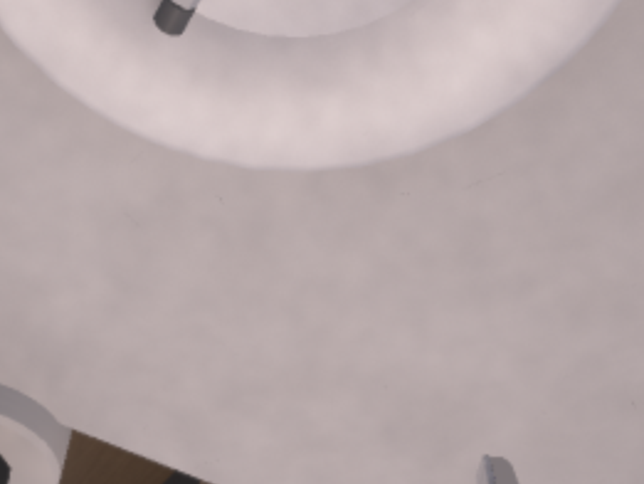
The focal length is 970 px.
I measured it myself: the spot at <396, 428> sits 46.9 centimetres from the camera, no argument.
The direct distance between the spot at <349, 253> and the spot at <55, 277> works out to 12.6 centimetres.
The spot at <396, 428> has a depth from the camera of 46.9 centimetres.
